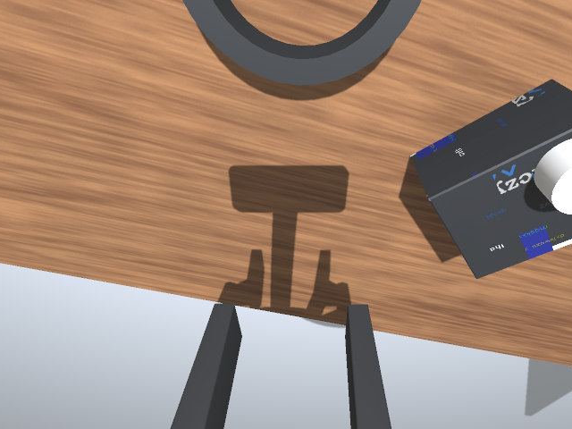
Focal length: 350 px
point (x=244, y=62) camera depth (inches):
5.8
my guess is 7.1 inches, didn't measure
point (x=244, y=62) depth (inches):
5.8
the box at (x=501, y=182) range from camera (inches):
5.9
